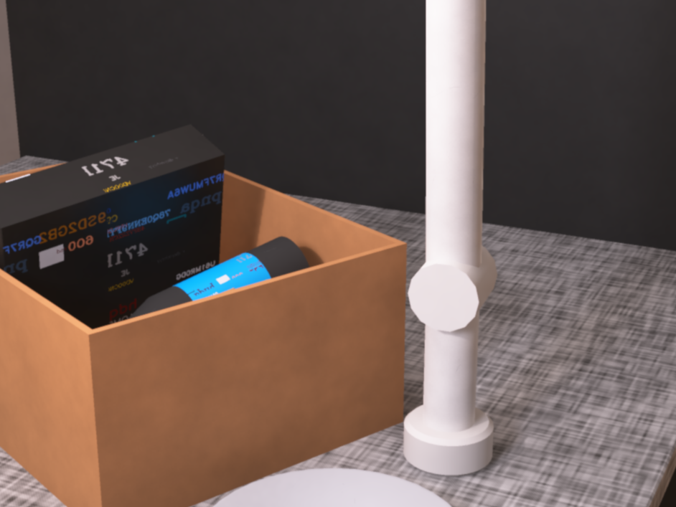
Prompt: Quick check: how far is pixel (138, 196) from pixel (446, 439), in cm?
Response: Straight line: 33.2 cm.

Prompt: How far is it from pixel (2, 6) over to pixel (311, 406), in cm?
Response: About 281.2 cm apart.

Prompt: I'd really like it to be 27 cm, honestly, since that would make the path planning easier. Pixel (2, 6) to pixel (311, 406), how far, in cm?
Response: The distance is about 281.2 cm.

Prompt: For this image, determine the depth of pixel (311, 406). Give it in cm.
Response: About 103.9 cm from the camera.

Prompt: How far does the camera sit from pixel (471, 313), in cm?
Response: It's 97.3 cm away.

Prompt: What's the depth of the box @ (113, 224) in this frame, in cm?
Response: The depth is 107.2 cm.

